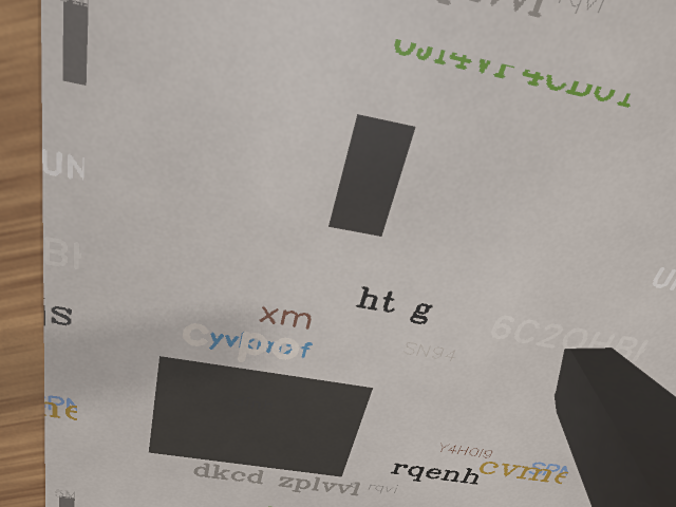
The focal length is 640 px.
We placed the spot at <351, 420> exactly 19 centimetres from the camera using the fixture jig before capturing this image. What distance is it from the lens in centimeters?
19 centimetres
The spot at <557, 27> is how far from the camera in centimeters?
roughly 13.2 centimetres
